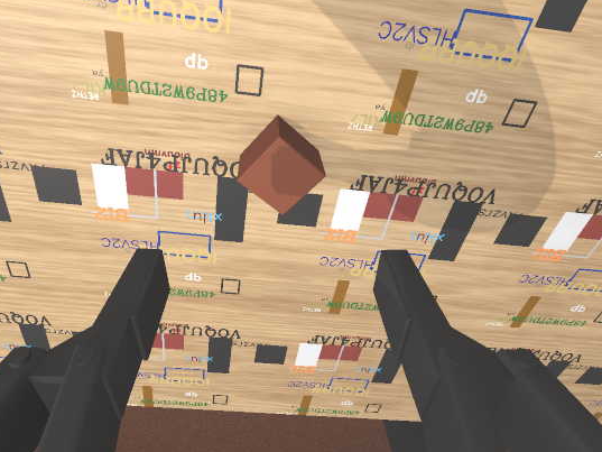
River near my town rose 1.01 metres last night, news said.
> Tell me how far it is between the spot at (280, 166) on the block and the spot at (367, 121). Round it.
~0.08 metres
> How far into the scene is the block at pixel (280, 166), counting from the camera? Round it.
~0.25 metres
